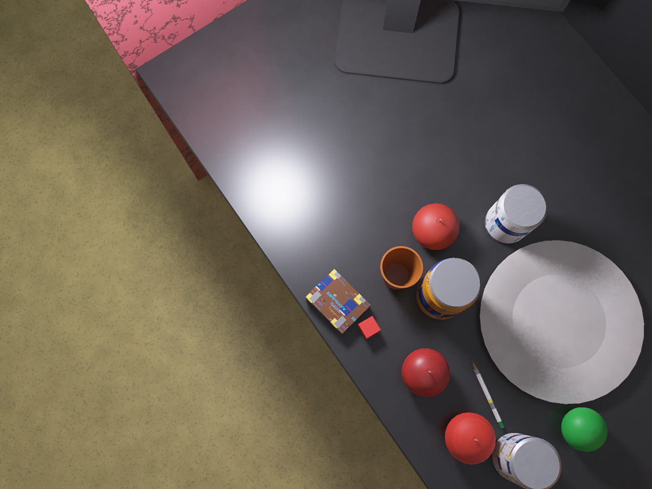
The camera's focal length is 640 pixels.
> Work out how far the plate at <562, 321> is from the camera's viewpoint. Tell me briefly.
107.1 cm, roughly.
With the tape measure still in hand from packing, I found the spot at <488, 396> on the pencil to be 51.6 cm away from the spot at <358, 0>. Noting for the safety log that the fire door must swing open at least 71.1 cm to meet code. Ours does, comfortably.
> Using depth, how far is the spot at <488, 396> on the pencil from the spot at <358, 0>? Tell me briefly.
51.6 cm
